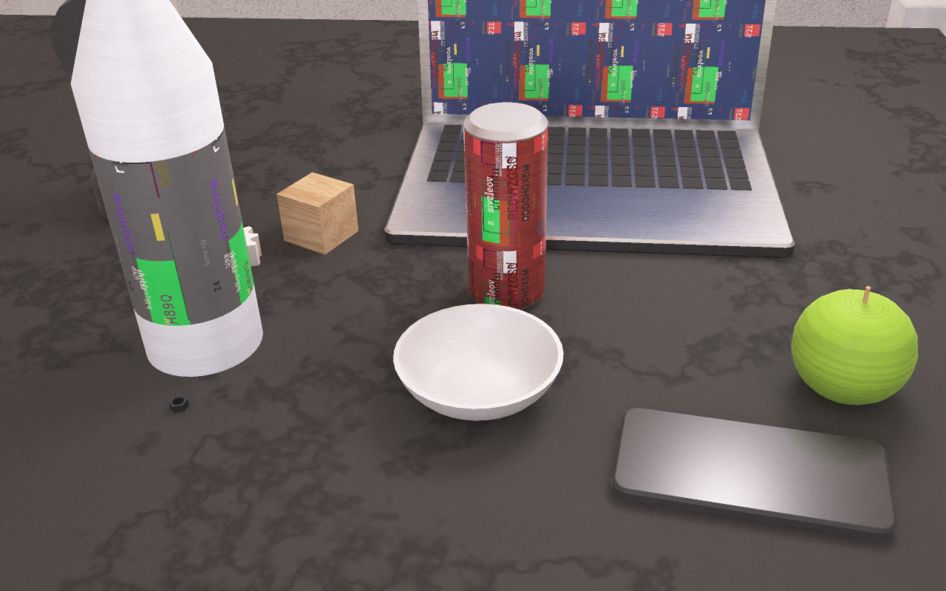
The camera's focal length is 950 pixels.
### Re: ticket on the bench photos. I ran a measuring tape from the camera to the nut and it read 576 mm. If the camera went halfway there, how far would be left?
288 mm

